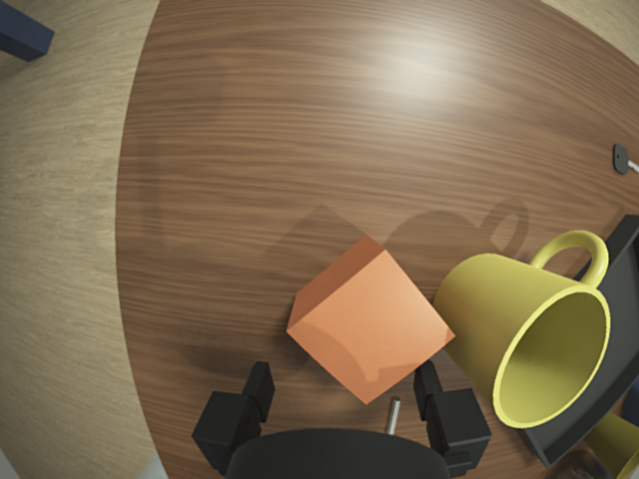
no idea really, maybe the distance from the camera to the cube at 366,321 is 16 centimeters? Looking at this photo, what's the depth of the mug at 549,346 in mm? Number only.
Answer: 138
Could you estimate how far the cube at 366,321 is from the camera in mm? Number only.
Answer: 124
